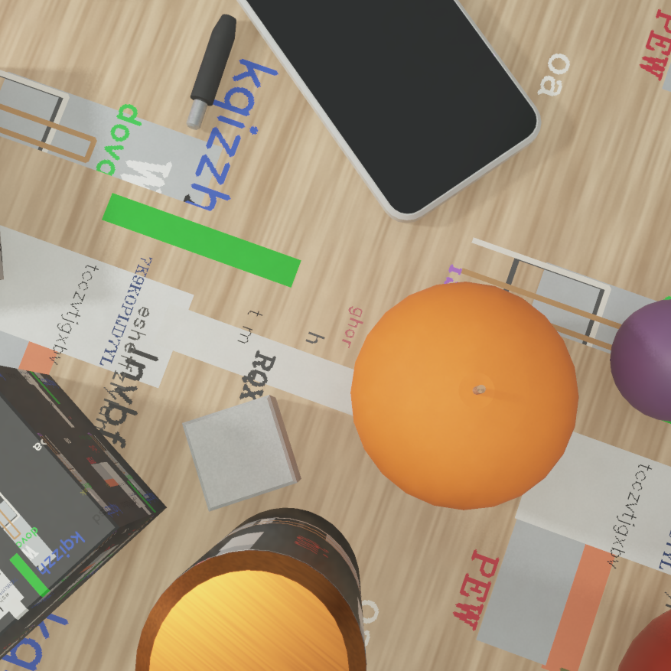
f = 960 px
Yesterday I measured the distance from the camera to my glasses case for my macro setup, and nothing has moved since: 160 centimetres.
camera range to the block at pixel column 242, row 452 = 32.4 centimetres
